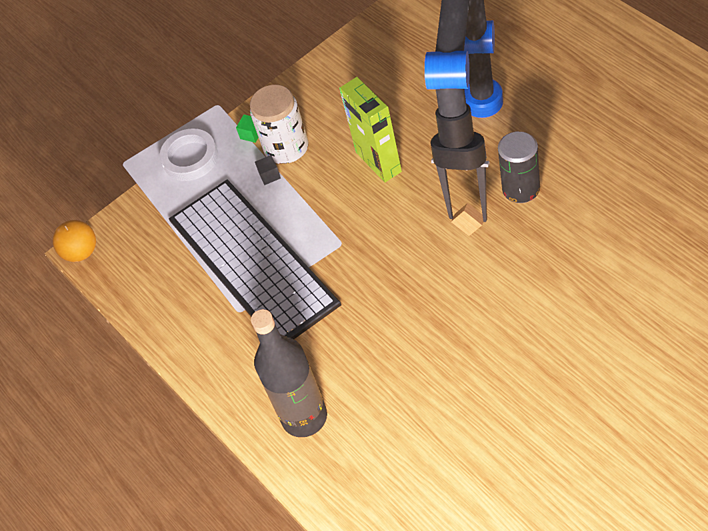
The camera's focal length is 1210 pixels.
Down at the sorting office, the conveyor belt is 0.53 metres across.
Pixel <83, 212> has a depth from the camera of 3.39 metres.
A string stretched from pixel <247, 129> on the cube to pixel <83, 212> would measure 1.27 metres.
